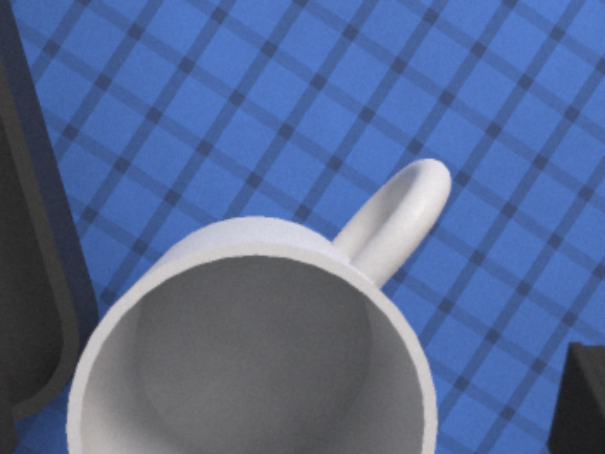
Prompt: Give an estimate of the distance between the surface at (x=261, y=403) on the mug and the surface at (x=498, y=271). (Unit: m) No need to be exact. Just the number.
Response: 0.09

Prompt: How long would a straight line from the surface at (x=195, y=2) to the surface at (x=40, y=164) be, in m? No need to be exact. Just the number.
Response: 0.07

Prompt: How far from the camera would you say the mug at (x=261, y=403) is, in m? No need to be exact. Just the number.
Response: 0.27

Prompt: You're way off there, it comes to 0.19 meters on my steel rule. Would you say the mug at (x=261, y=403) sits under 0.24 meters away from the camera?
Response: yep

